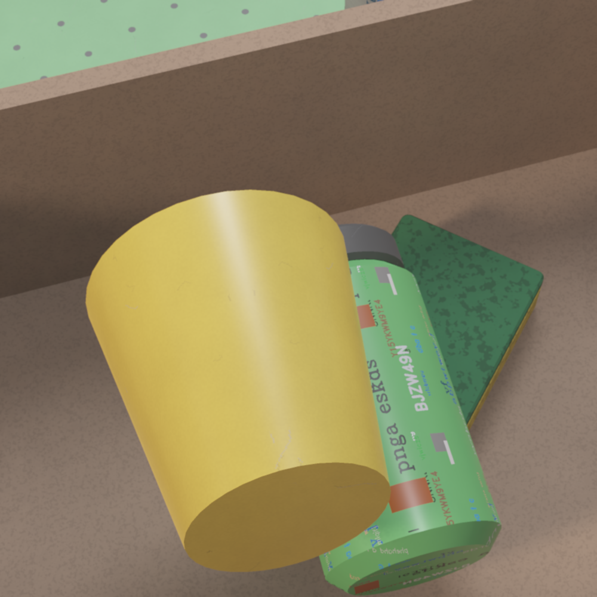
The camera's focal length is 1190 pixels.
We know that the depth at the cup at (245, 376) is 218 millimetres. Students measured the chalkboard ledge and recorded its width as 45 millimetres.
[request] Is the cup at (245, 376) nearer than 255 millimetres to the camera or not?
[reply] Yep.
